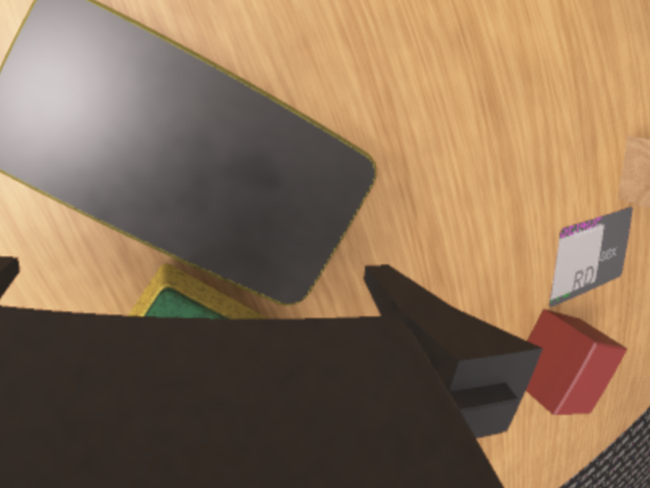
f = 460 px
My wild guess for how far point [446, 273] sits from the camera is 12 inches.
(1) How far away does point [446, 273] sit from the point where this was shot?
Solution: Around 9.3 inches.
